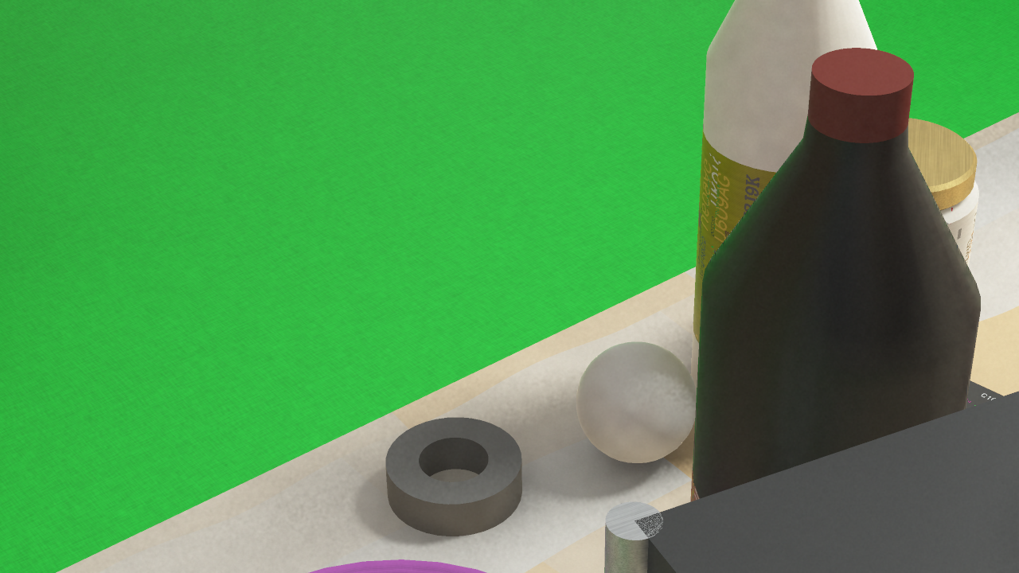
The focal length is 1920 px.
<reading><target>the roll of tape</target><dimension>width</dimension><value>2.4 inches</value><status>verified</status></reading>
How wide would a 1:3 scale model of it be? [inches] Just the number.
0.8
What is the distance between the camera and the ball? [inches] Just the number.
34.1
